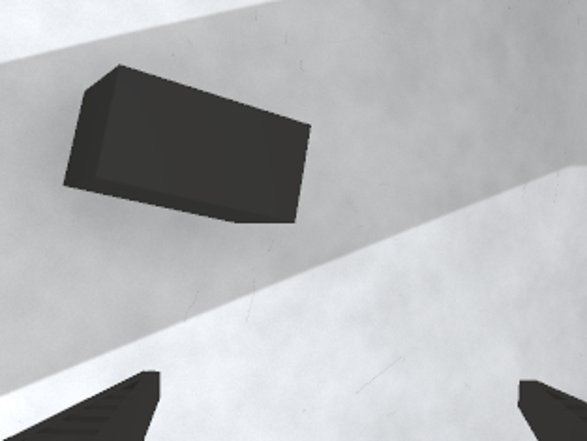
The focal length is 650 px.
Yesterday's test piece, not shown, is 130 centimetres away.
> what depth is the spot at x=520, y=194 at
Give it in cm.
Approximately 41.8 centimetres
